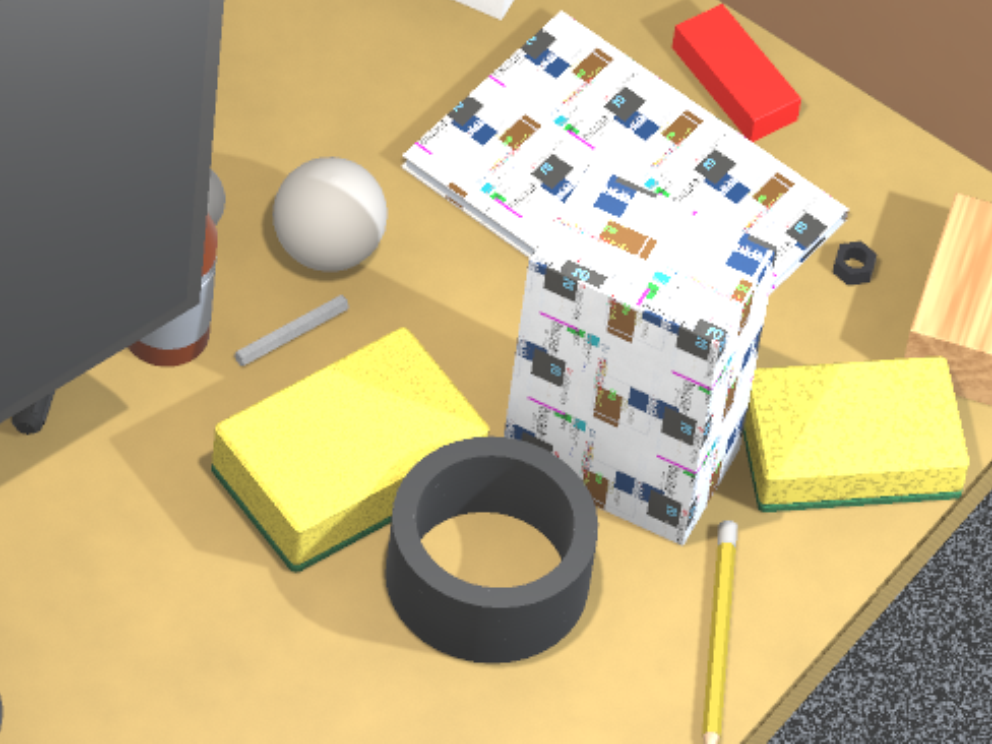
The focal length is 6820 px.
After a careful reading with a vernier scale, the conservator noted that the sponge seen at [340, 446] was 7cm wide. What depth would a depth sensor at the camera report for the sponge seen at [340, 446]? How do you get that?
Actual span = 7.0 cm (as stated)
Opposite edges: (310, 375), (389, 522)
Apparent span = sqrt((389 - 310)^2 + (522 - 375)^2) = 167 px
Distance from the camera = focal length * actual span / apparent span = 6820 * 7.0 / 167 = 285.9 cm
